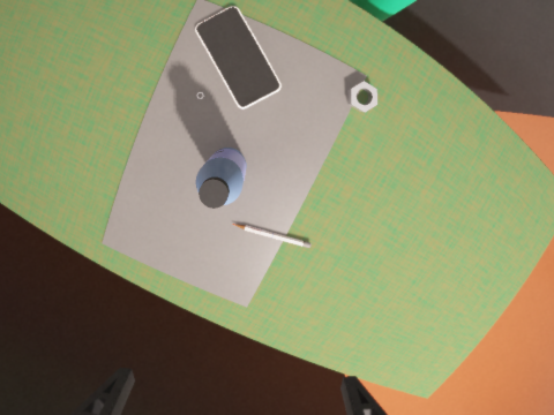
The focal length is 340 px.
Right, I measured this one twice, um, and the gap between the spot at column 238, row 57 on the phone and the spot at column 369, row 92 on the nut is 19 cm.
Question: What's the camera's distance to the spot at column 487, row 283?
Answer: ~57.7 cm

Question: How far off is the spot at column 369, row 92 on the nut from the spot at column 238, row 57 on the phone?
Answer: 19 cm

